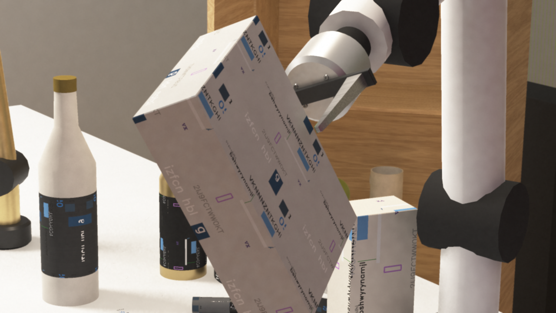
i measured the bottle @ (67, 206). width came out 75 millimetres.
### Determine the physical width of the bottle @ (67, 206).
75 millimetres.

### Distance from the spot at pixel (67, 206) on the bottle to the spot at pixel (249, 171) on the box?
724 millimetres.

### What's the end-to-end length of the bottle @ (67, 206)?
307 millimetres.

